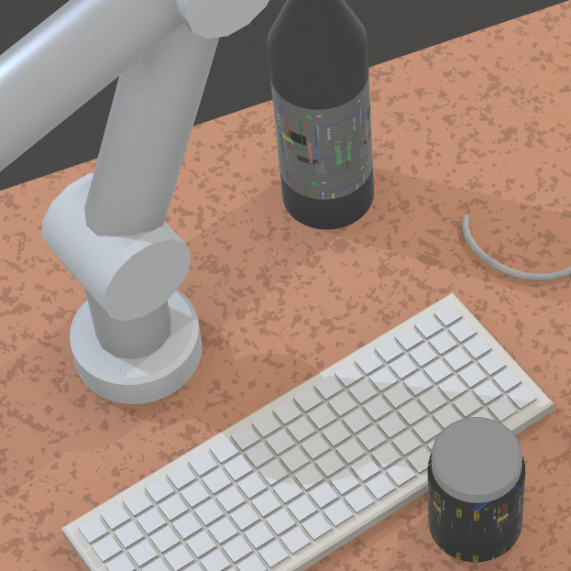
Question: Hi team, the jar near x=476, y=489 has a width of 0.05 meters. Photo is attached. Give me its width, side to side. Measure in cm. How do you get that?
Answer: Physical span = 5.0 cm, as given
Answer: 5.0 cm
